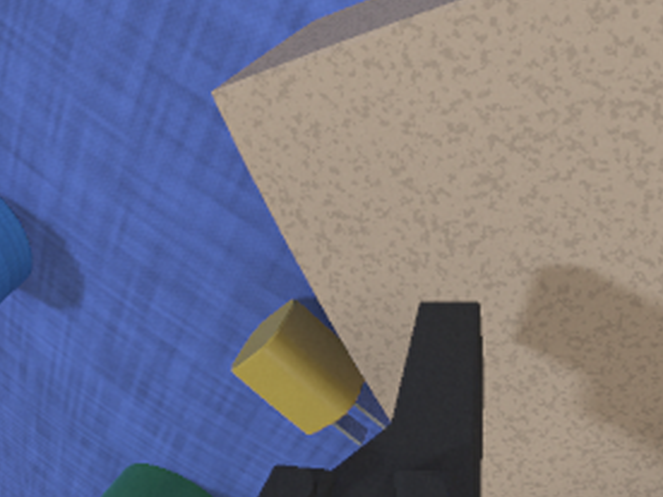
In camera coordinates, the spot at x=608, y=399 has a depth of 4.7in.
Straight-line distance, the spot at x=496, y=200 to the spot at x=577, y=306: 1in.
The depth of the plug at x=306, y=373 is 7.2in.
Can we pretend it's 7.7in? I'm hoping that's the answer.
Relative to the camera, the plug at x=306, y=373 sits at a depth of 7.2in.
